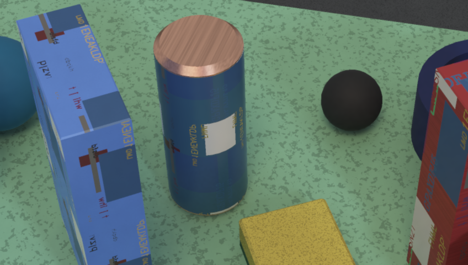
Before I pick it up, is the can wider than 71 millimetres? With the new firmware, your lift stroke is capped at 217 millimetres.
no
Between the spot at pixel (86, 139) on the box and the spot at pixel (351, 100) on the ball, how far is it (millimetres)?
252
